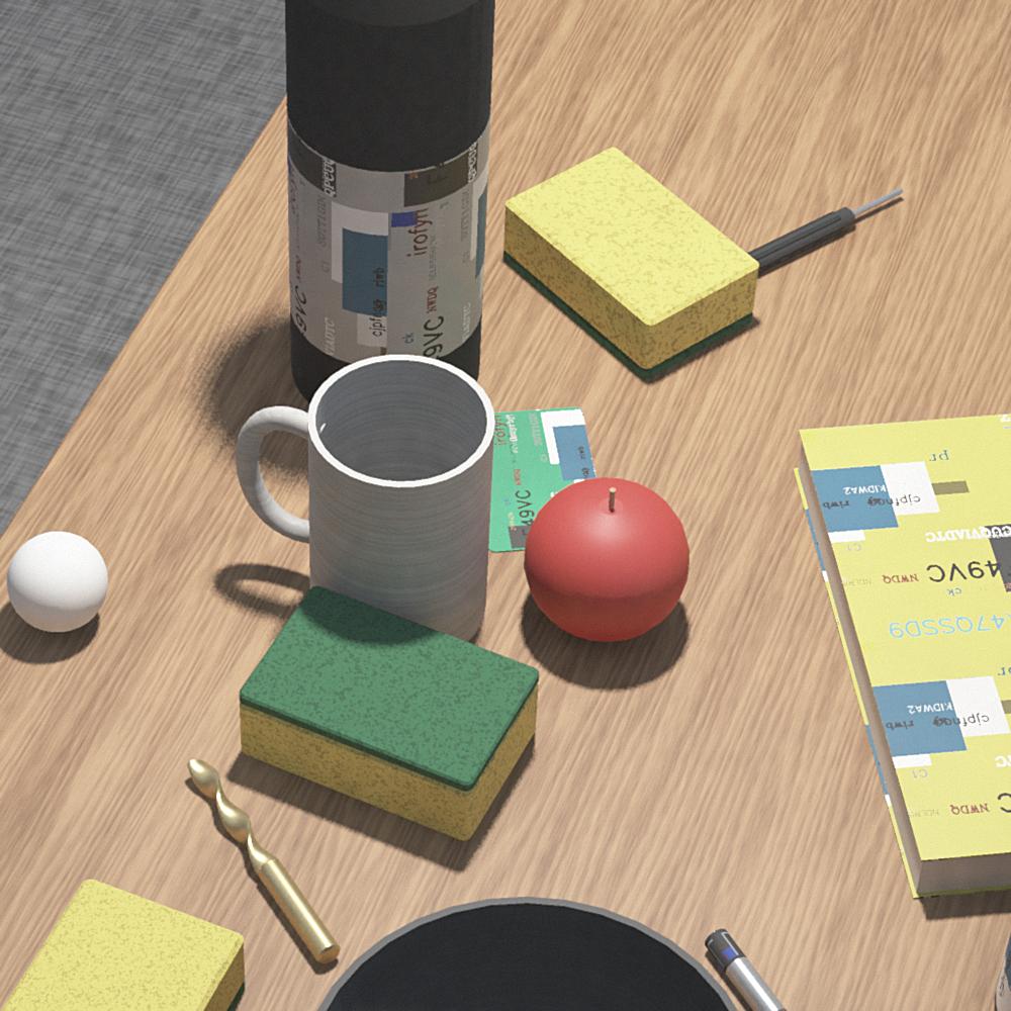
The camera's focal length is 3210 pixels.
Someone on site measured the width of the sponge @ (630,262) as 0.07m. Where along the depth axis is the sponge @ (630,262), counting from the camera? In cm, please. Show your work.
True span: about 7.0 cm (your figure)
Endpoints: (576, 322), (680, 201)
Span in pixels = sqrt((680 - 576)^2 + (322 - 201)^2) = 160 px
Distance = focal length * true span / span in pixels = 3210 * 7.0 / 160 = 140.4 cm
